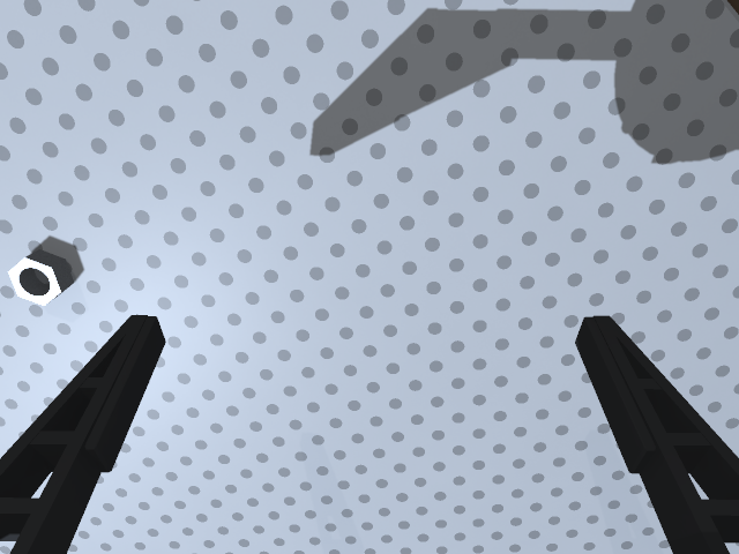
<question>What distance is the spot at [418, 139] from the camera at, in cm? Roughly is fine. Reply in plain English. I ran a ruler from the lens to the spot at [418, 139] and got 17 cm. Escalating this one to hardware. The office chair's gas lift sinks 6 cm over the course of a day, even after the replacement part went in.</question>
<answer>I'll go with the given 17 cm.</answer>
